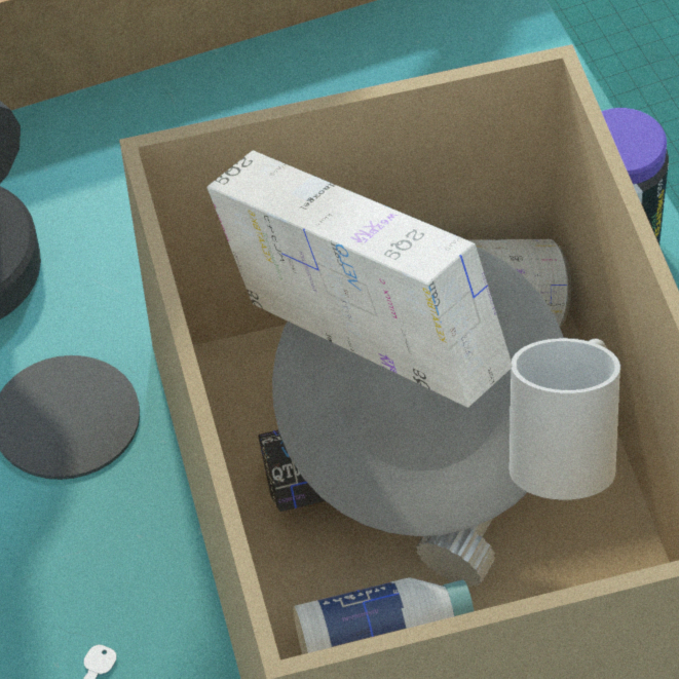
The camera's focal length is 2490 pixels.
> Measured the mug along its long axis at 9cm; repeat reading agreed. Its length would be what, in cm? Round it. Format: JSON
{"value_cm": 9}
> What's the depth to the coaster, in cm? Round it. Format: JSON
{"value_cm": 153}
